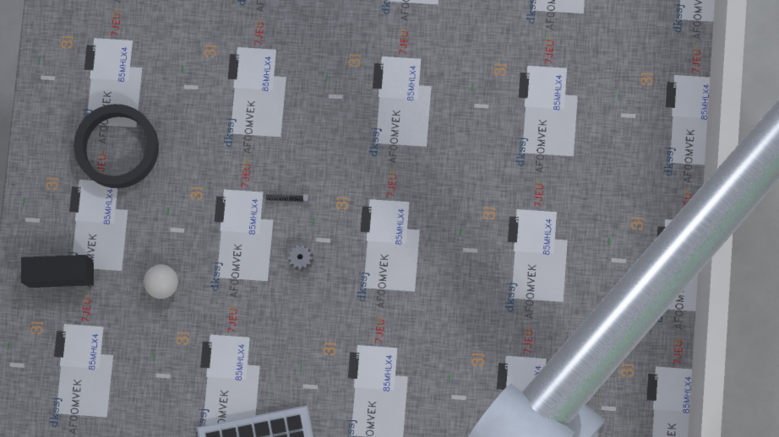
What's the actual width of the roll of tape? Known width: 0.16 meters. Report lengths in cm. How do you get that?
Real size: about 16.0 cm (as stated)
So the width is 16.0 cm.
